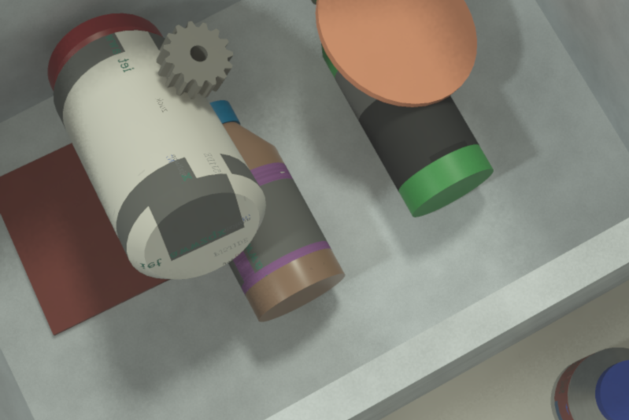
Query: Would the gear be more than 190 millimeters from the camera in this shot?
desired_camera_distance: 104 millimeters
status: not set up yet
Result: Yes.
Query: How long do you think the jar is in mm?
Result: Approx. 141 millimeters.
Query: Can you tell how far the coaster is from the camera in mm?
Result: Approx. 580 millimeters.
